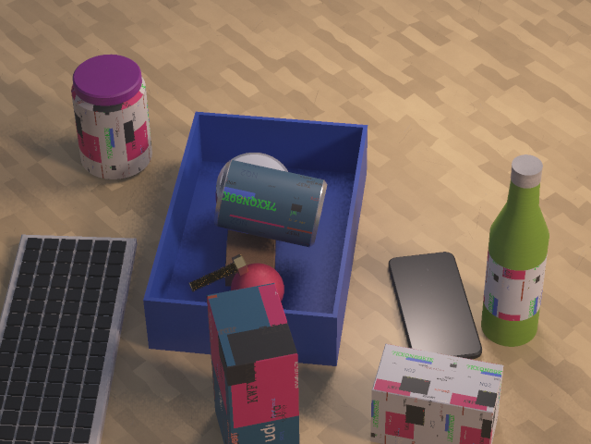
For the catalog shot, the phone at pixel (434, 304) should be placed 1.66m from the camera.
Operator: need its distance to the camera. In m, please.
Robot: 1.77m
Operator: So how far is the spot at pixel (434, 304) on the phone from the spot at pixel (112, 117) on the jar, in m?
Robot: 0.42m
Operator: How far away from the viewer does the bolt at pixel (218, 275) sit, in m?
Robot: 1.73m
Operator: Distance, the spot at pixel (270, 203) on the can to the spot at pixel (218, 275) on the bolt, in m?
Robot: 0.09m
